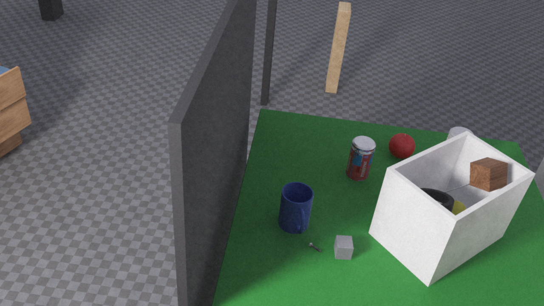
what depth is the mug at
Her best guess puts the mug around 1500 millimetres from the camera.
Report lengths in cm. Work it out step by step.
Actual span ≈ 7.5 cm
Opposite edges: (280, 206), (310, 209)
Apparent span = √((310 - 280)² + (209 - 206)²) = 30 px
Focal length ≈ 510 px
Distance from the camera = focal length · actual span / apparent span = 510 · 7.5 / 30 = 127.5 cm
